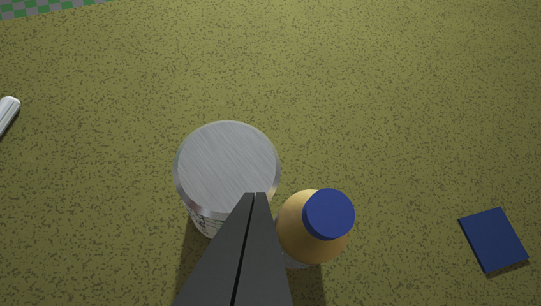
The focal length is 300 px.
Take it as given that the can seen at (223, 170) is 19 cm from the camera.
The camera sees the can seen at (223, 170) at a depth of 19 cm.
